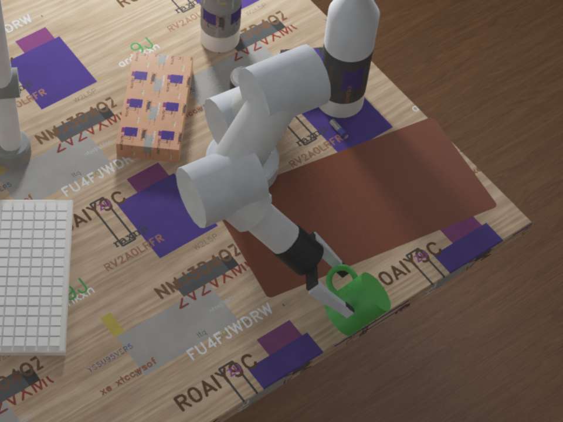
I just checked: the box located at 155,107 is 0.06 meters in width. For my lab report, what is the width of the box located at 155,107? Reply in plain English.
From what you told me, 0.06 meters.
